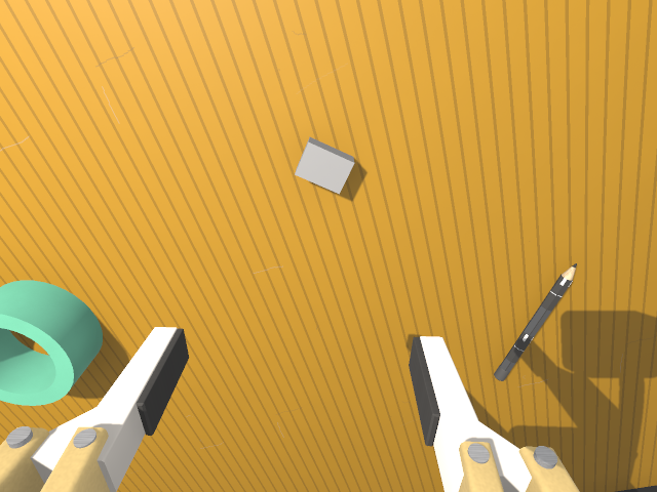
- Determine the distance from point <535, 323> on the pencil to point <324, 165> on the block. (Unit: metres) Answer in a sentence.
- The segment joining point <535, 323> on the pencil and point <324, 165> on the block has a length of 0.245 m.
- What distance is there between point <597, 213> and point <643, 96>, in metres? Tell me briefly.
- The straight-line distance between point <597, 213> and point <643, 96> is 0.09 m.
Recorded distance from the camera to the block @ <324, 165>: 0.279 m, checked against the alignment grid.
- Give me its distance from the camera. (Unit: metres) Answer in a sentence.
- The camera sees the block @ <324, 165> at a depth of 0.279 m.
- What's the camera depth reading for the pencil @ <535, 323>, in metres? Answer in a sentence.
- The distance from the camera to the pencil @ <535, 323> is 0.354 m.
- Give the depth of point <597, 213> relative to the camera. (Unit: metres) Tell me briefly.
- Along the camera's viewing axis, point <597, 213> is 0.314 m out.
